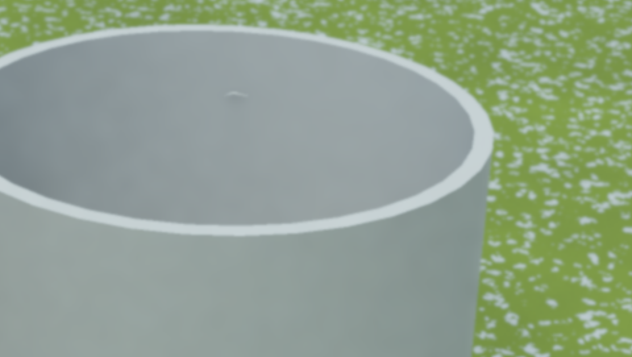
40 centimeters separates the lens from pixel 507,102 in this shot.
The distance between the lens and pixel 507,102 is 40 centimeters.
